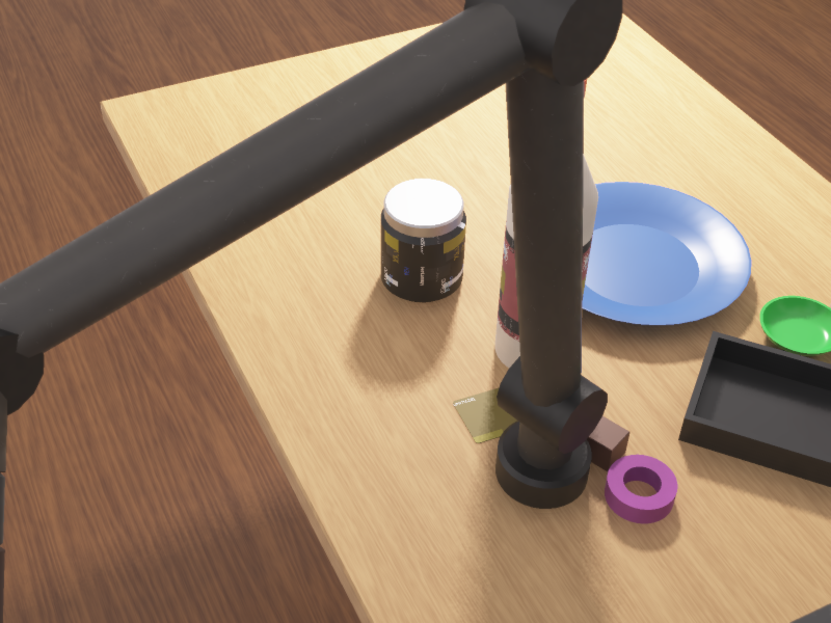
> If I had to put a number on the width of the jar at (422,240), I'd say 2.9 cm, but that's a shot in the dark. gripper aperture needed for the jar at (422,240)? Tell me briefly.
Somewhere near 8.1 cm.
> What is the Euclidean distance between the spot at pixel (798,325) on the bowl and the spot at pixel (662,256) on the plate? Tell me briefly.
About 15.5 cm.
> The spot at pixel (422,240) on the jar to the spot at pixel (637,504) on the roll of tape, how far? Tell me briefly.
It comes to 32 cm.
